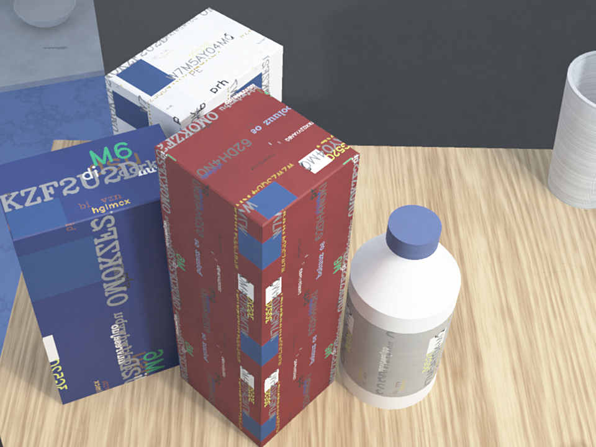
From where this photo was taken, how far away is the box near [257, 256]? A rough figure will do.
roughly 43 centimeters
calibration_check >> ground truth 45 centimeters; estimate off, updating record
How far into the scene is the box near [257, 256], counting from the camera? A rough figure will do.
45 centimeters
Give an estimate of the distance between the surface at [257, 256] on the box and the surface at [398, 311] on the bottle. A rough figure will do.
roughly 12 centimeters
